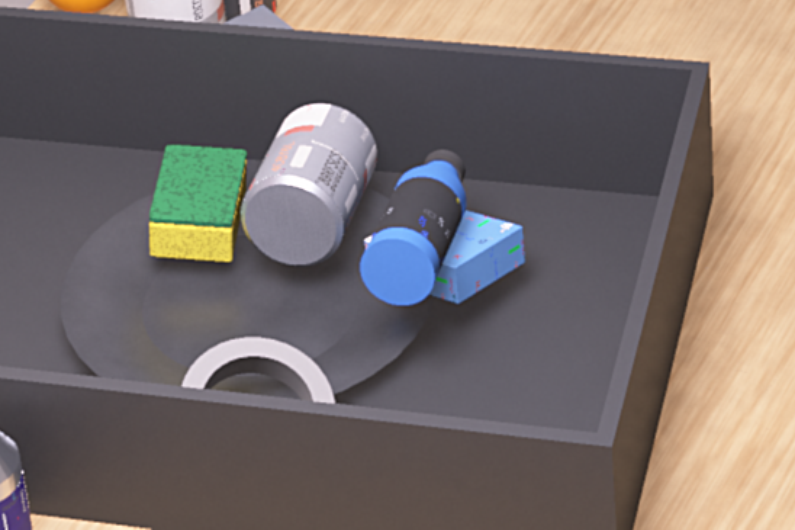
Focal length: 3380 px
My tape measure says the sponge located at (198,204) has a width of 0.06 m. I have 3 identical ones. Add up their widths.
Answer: 0.18 m
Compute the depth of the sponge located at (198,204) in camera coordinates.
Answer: 2.25 m
